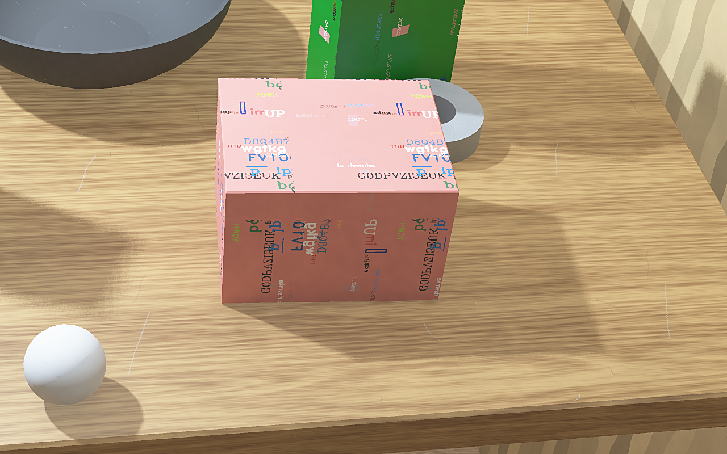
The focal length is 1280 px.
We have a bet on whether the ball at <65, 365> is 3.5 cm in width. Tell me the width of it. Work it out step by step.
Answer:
Depth ≈ 62.6 cm
Edges: (23, 364), (105, 364)
Size in the image = 105 − 23 = 82 px
Physical size = depth × size in the image / focal length = 62.6 × 82 / 1280 = 4.0 cm
